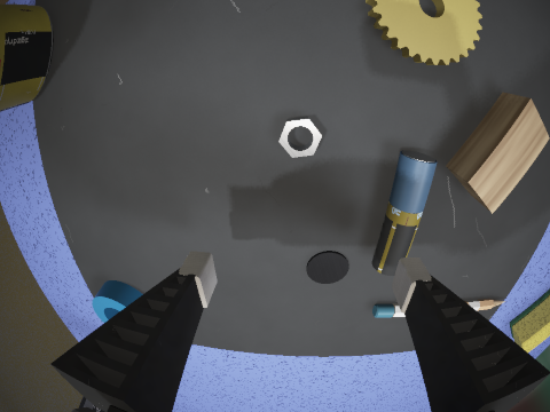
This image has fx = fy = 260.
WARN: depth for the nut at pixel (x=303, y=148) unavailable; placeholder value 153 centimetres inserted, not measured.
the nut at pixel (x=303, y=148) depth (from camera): 11 centimetres
